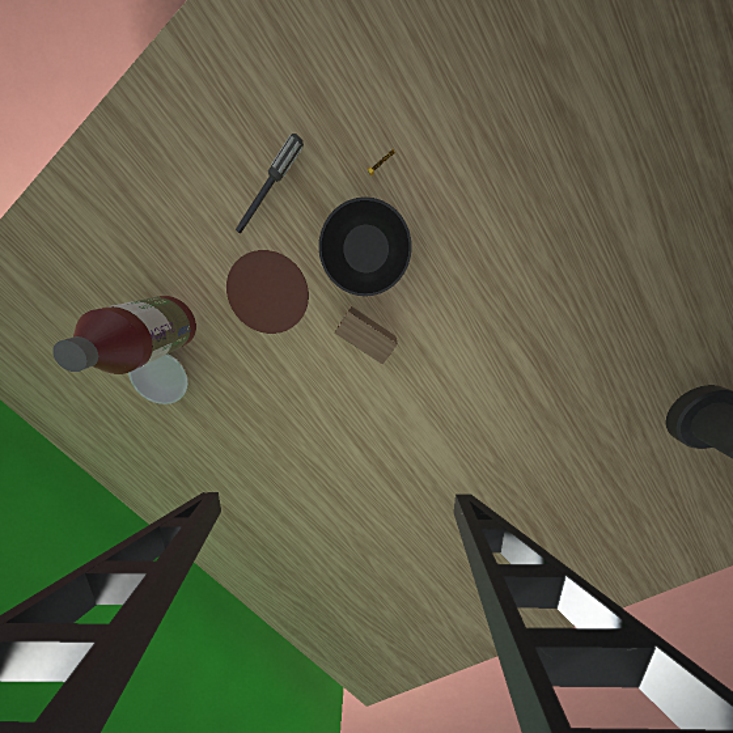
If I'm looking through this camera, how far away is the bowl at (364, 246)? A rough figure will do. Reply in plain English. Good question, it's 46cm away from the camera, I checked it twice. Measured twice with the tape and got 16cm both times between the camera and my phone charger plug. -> 46cm.
